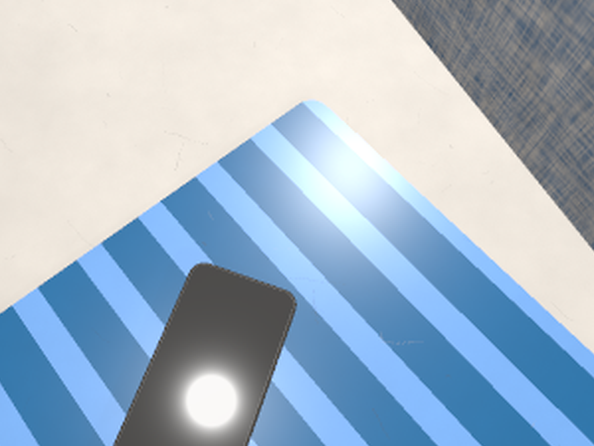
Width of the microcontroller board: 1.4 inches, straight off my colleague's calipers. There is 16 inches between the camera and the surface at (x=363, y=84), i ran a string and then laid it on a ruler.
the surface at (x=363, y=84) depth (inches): 16
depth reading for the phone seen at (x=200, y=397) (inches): 11.4
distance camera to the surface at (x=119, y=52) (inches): 16
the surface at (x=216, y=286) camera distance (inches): 12.6
